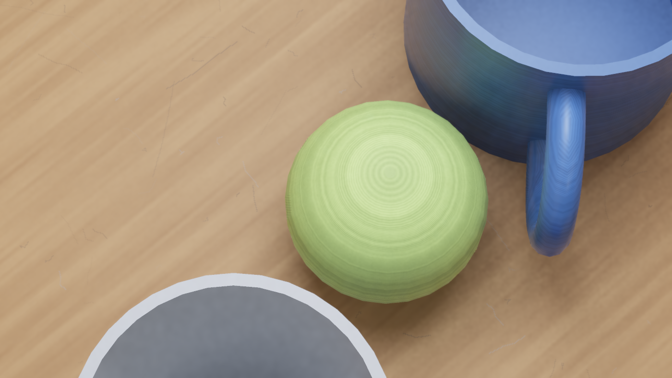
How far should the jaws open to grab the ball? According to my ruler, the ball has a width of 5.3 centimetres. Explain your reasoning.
Actual span: about 5.3 cm (as stated)
Answer: 5.3 cm
